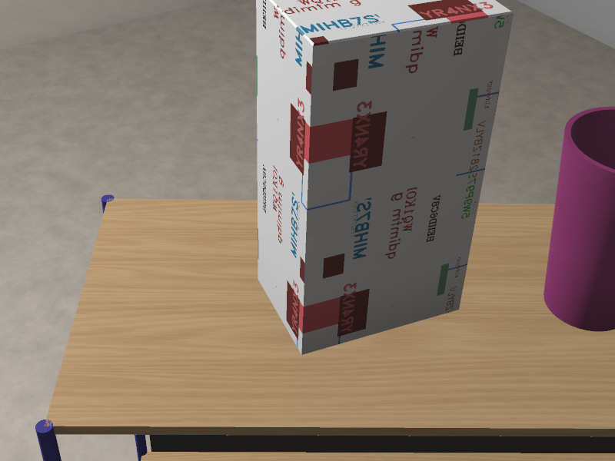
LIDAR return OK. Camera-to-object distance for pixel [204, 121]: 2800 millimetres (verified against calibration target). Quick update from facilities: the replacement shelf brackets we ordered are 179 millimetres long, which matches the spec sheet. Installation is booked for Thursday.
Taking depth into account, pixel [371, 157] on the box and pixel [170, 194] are 2120 millimetres apart.
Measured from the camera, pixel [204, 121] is 2800 millimetres away.
